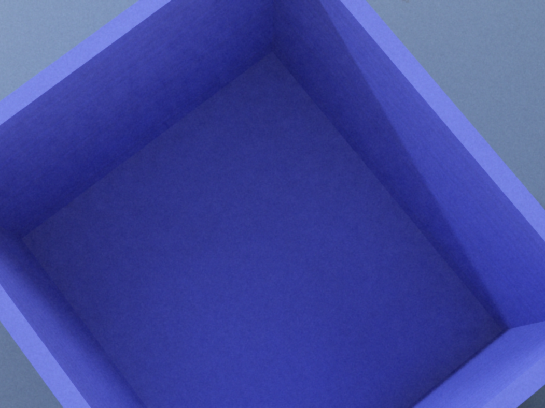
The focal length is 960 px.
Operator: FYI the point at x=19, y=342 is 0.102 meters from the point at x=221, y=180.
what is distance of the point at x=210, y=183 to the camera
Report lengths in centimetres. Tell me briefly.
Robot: The point at x=210, y=183 sits 27.9 centimetres from the camera.
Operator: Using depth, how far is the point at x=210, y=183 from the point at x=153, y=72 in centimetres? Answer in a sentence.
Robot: The distance from the point at x=210, y=183 to the point at x=153, y=72 is 5.4 centimetres.
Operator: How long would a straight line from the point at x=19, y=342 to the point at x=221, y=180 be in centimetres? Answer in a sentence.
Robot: The vector from the point at x=19, y=342 to the point at x=221, y=180 has a length of 10.2 centimetres.
